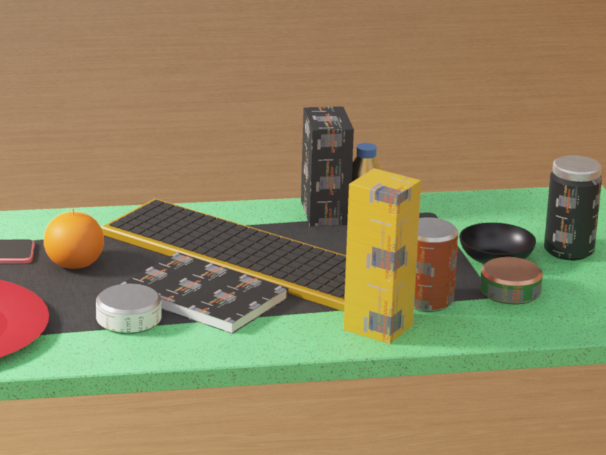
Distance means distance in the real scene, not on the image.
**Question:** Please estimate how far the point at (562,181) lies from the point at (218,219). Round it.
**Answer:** Straight line: 50 cm.

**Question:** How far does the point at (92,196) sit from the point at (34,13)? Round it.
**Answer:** 153 cm

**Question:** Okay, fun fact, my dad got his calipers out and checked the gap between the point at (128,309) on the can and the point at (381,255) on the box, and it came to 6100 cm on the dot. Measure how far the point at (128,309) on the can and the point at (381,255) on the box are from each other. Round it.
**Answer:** Roughly 34 cm. The 6100 cm figure must have the wrong number or unit.

